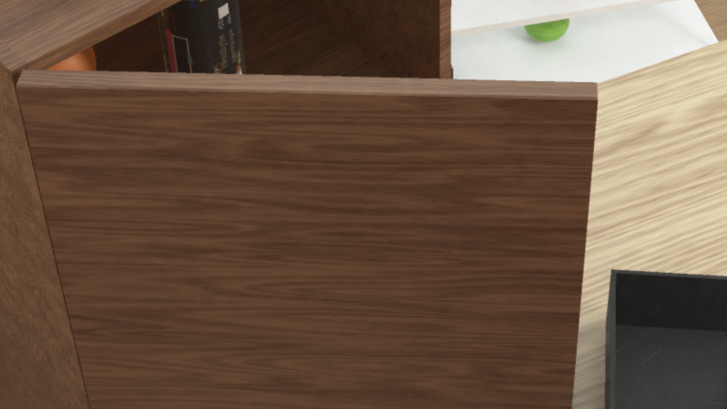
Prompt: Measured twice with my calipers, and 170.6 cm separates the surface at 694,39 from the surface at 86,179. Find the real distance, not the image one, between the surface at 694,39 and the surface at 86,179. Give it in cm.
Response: Straight line: 170.6 cm.

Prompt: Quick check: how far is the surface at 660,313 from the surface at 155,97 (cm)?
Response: Straight line: 80.4 cm.

